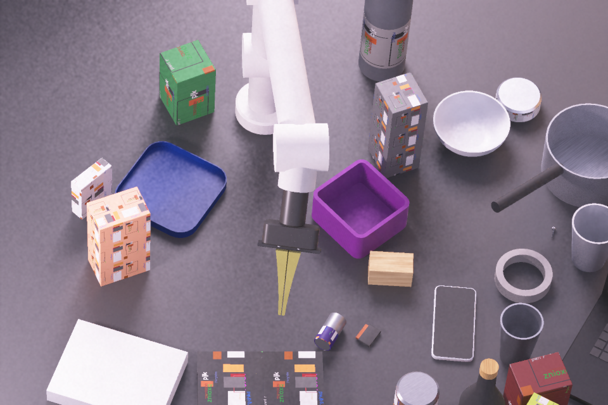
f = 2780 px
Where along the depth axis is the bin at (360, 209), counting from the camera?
16.5 ft
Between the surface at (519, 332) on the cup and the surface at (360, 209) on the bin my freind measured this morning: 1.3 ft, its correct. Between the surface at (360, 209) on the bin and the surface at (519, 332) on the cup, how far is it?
1.3 ft
